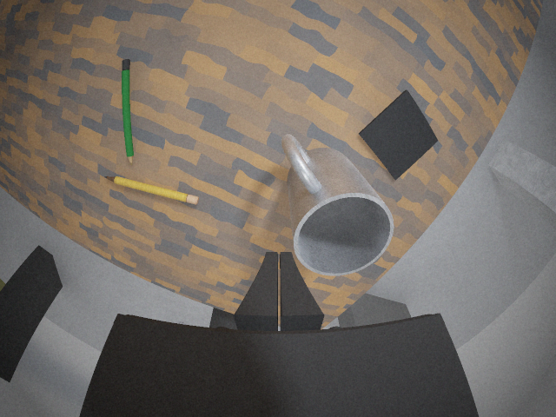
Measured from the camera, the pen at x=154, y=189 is 23.7 cm away.
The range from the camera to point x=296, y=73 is 18.7 cm.
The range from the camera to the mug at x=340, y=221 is 23 cm.
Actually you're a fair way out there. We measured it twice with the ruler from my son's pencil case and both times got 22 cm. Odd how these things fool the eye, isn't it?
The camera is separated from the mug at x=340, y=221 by 22 cm.
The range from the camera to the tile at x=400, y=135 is 20.3 cm.
